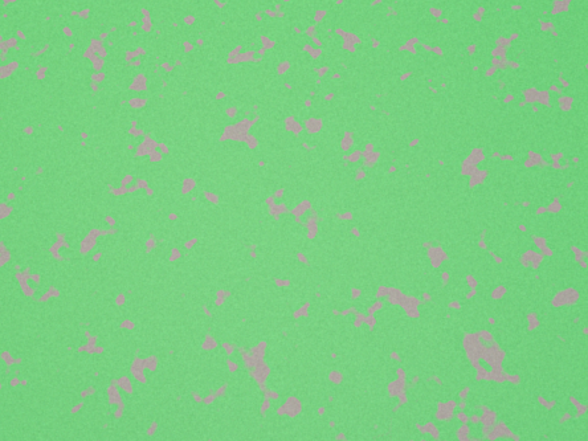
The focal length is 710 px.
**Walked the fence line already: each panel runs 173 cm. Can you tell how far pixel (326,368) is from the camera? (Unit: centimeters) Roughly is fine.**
19 cm

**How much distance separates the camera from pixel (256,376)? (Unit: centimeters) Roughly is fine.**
19 cm

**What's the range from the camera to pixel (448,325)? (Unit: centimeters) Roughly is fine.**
19 cm

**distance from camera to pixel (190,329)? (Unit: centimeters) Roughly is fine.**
20 cm

